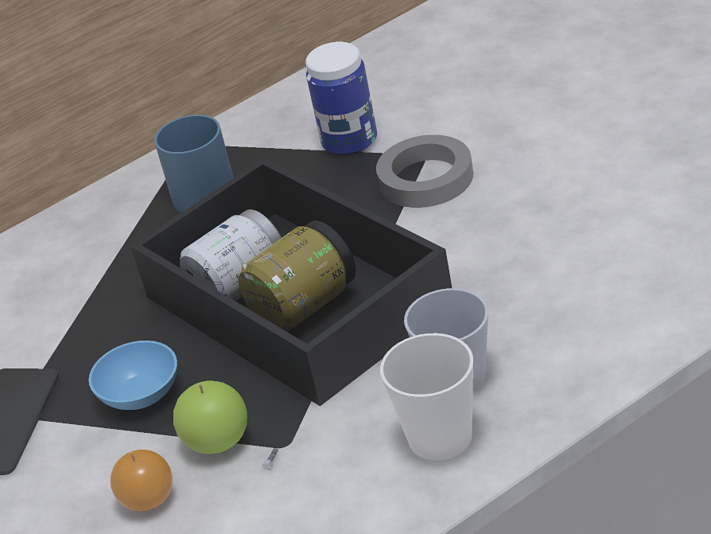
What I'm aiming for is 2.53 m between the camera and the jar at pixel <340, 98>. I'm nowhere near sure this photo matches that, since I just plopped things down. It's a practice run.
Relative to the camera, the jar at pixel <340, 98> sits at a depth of 1.95 m.
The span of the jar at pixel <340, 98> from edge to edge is 0.07 m.
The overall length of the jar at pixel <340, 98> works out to 0.14 m.
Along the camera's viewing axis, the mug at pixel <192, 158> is 1.92 m out.
